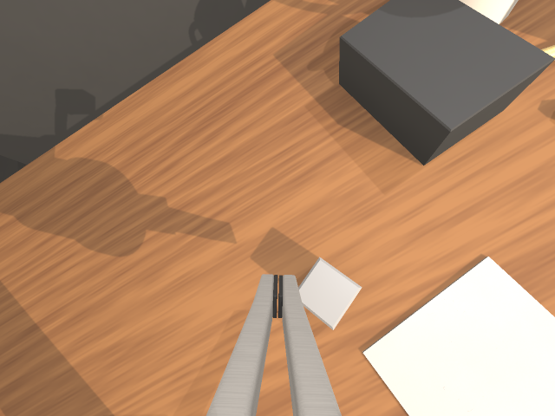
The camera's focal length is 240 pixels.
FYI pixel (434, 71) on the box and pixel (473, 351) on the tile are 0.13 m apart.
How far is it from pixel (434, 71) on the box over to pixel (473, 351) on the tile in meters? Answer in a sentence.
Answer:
I get 0.13 m.
